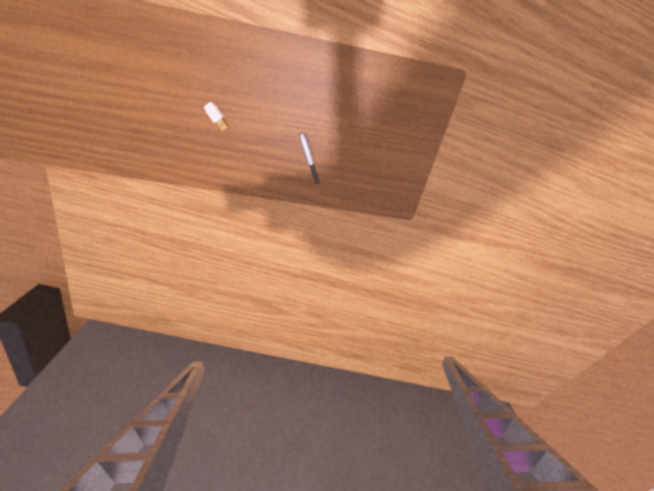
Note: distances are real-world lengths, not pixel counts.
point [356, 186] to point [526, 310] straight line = 16.7in
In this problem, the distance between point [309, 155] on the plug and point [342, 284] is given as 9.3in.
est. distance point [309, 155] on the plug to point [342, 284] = 9.3in
